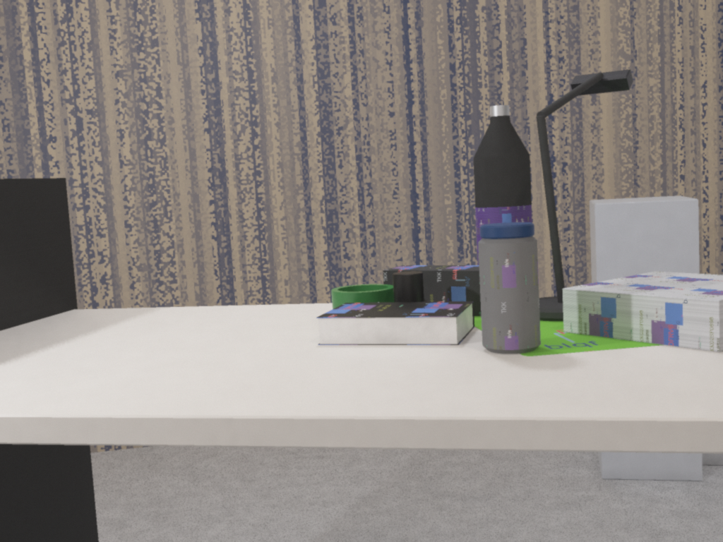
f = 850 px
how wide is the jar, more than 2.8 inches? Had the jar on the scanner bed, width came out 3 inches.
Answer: yes
